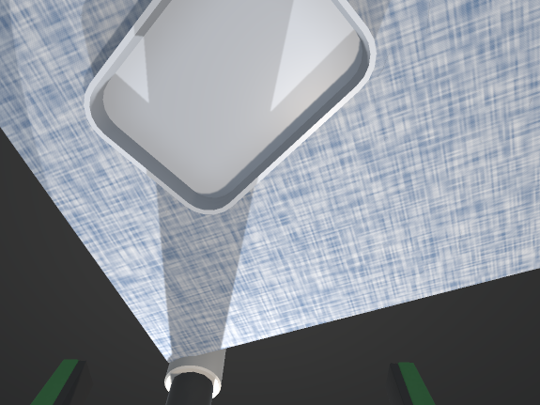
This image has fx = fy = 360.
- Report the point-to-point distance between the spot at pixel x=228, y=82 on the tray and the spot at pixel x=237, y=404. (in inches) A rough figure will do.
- 72 inches
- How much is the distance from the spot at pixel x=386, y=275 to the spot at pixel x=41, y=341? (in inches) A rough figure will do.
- 67 inches
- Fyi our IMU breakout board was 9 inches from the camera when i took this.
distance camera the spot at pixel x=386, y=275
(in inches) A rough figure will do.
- 19 inches
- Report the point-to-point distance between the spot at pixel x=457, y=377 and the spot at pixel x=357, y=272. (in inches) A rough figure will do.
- 63 inches
